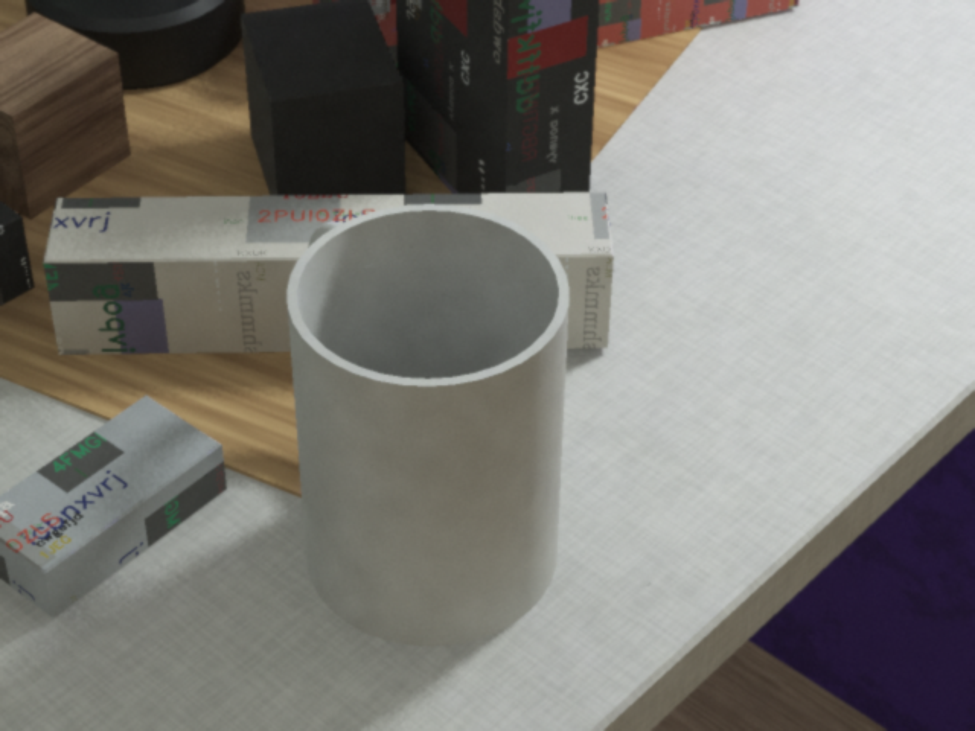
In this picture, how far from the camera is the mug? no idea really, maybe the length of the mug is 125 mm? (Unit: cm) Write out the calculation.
Actual size ≈ 13.8 cm
Opposite edges: (428, 204), (428, 644)
Apparent size = 644 - 204 = 440 px
Focal length ≈ 2080 px
Distance = focal length · actual size / apparent size = 2080 · 13.8 / 440 = 65.2 cm
